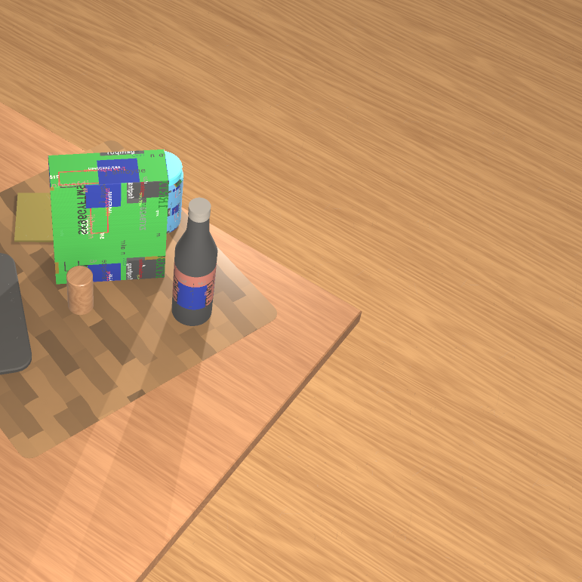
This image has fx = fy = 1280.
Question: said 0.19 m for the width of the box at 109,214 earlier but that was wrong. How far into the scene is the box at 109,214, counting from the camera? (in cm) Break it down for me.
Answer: Actual size ≈ 16.3 cm
Edges: (52, 219), (167, 212)
Size in pixels = √((167 − 52)² + (219 − 212)²) = 115 px
Depth = focal length × actual size / size in pixels = 1280 × 16.3 / 115 = 181.4 cm
